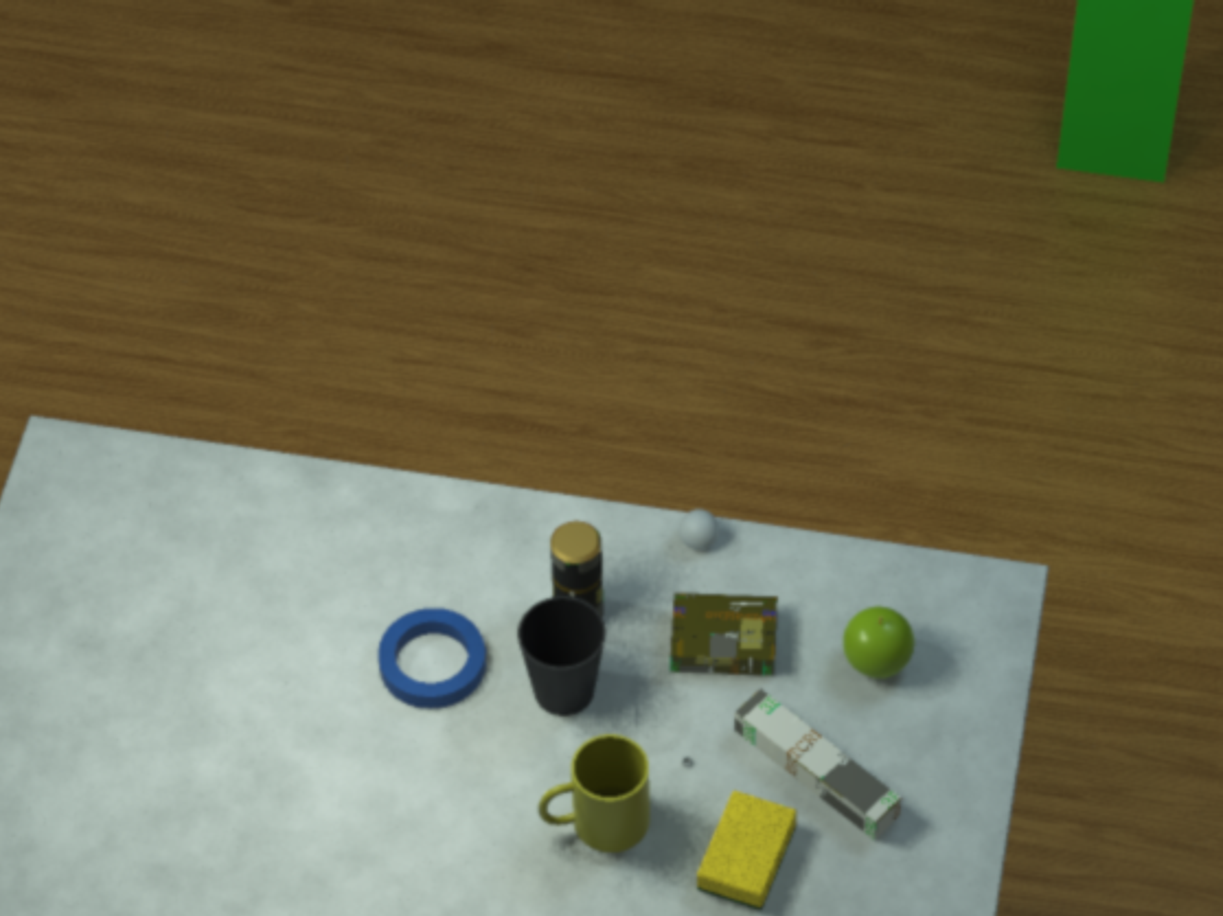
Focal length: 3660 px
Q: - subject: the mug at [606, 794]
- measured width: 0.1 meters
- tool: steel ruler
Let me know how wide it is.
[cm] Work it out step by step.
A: Physical size ≈ 10.0 cm (from the question)
No estimate is needed, so the answer is 10.0 cm.
